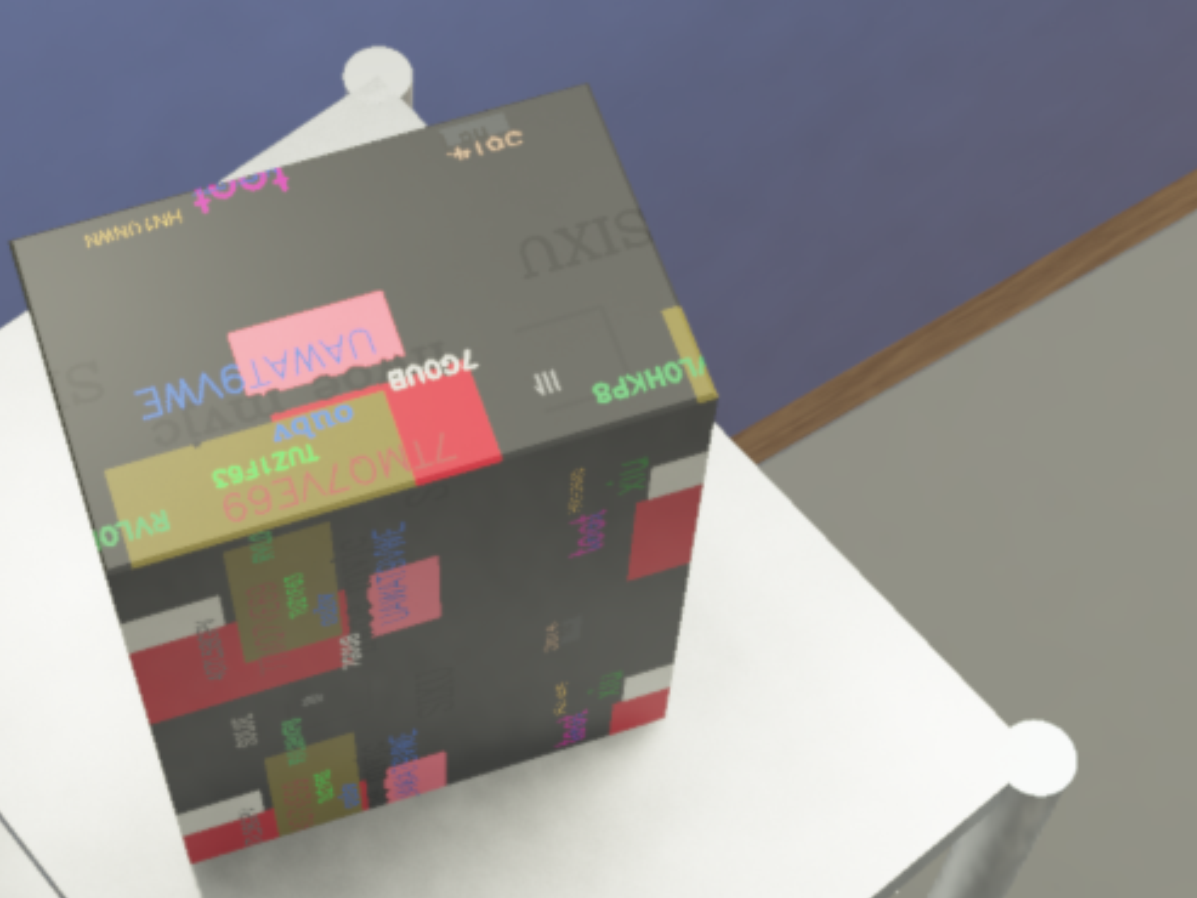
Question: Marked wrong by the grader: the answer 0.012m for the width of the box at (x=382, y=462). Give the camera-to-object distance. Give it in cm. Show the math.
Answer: Real size: about 10.4 cm
Edge pixels: (97, 553), (706, 378)
Apparent size = sqrt((706 - 97)^2 + (553 - 378)^2) = 634 px
Focal length: about 2770 px
Depth = focal length * real size / apparent size = 2770 * 10.4 / 634 = 45.4 cm
